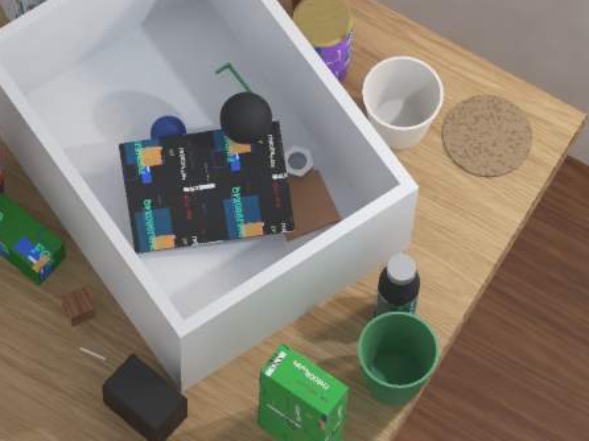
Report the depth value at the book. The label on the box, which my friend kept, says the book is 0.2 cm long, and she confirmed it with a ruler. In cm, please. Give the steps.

0.2 cm can't be right, so I'll go by the picture.
Actual span ≈ 17.5 cm
Edges: (127, 198), (287, 175)
Apparent span = √((287 − 127)² + (198 − 175)²) = 162 px
Focal length ≈ 3230 px
Distance = focal length × actual span ÷ apparent span = 3230 × 17.5 ÷ 162 = 348.9 cm
